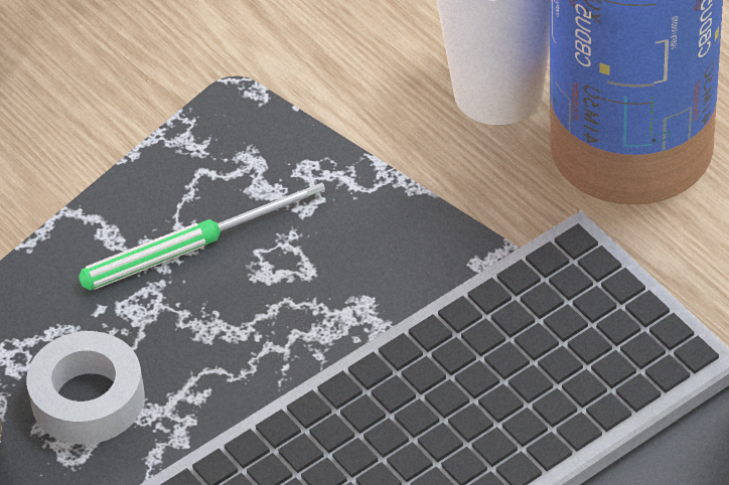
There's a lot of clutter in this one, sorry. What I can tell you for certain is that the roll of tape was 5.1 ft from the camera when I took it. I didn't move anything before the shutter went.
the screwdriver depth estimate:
5.2 ft
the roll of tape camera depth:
5.1 ft
